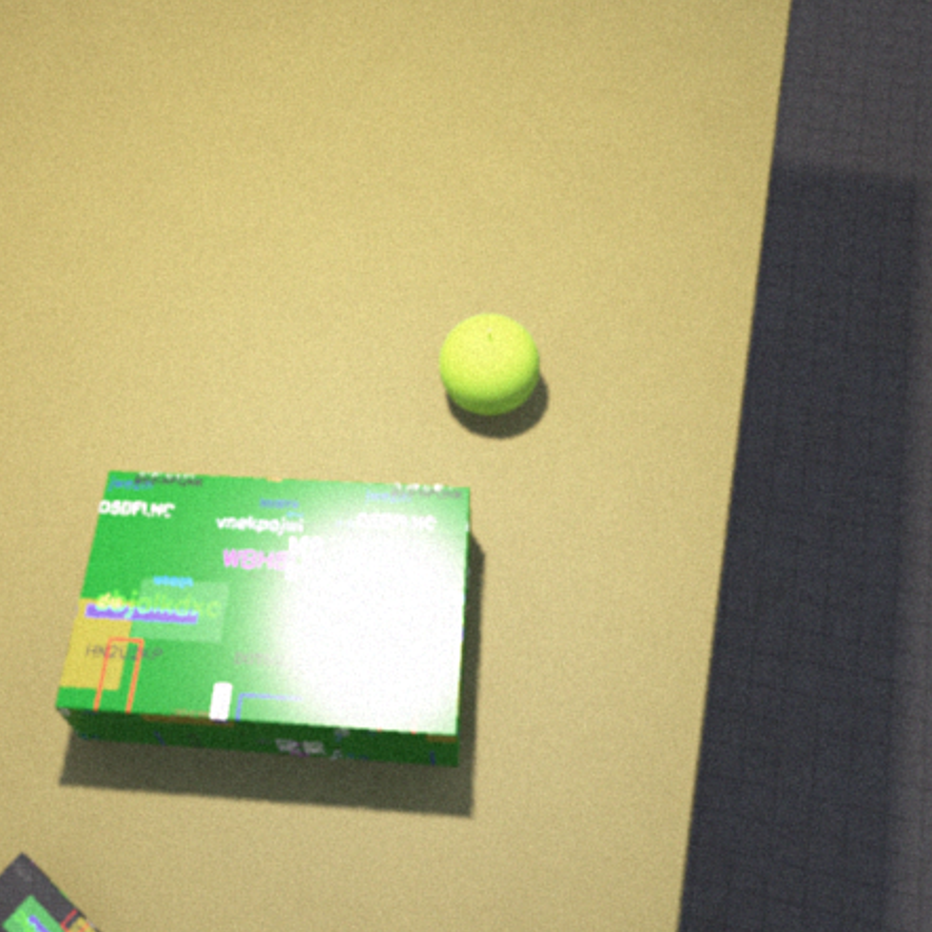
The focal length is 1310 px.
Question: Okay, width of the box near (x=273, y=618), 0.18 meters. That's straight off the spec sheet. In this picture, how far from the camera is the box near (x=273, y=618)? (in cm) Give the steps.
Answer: Physical size = 18.0 cm (your figure)
Edge pixels: (255, 751), (273, 480)
Size in pixels = √((273 − 255)² + (751 − 480)²) = 272 px
Distance from the camera = focal length × physical size / size in pixels = 1310 × 18.0 / 272 = 86.7 cm
